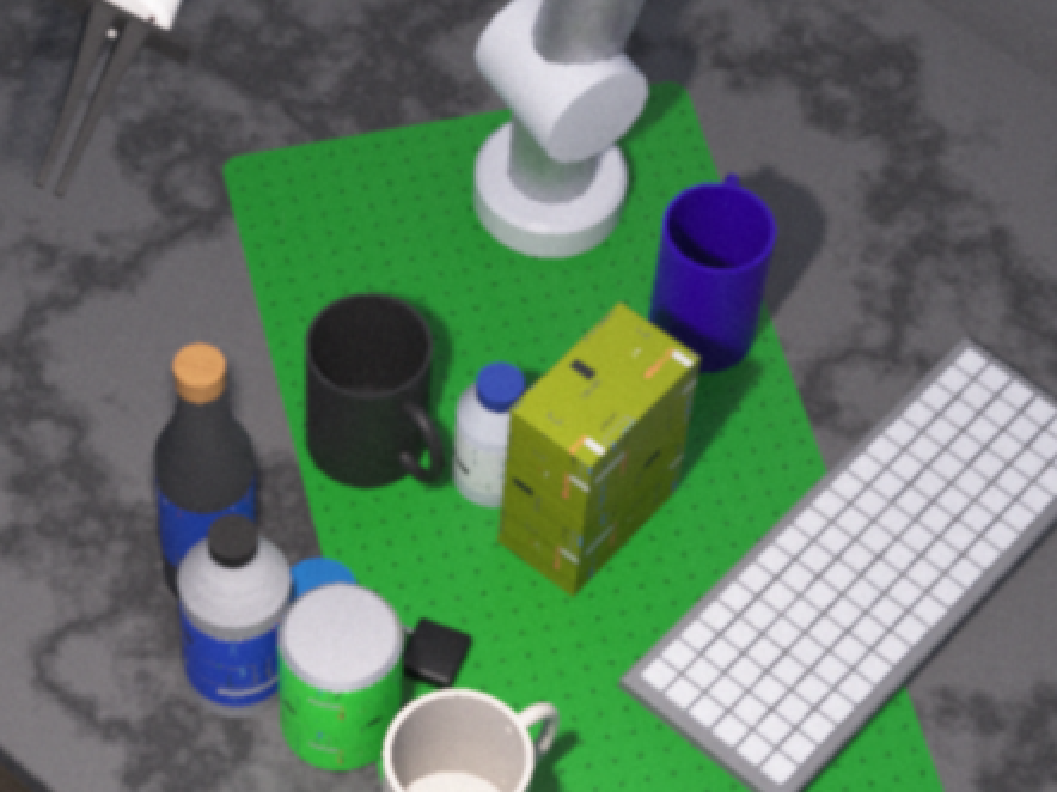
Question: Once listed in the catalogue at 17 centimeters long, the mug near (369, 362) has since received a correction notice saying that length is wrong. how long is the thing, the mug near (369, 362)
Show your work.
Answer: Distance ≈ 204.7 cm
Endpoints: (366, 292), (376, 486)
Span in pixels = √((376 - 366)² + (486 - 292)²) = 194 px
Focal length ≈ 3180 px
Actual span = distance · span in pixels / focal length = 204.7 · 194 / 3180 = 12.5 cm
